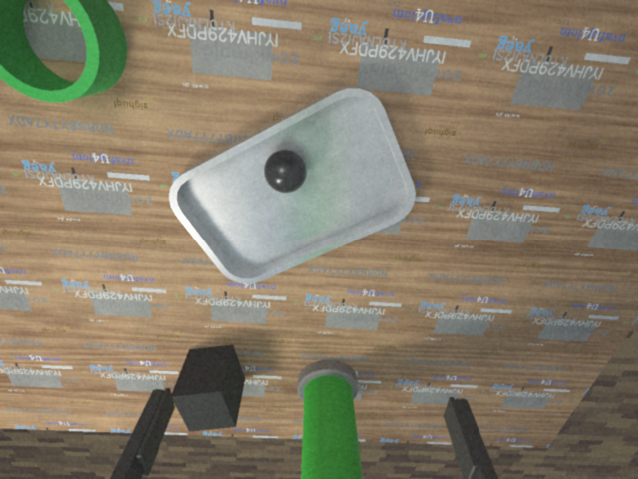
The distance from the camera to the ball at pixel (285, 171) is 32.7 centimeters.
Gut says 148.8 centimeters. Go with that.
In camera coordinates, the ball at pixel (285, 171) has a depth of 32.7 centimeters.
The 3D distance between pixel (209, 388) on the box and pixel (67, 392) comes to 27.5 centimeters.
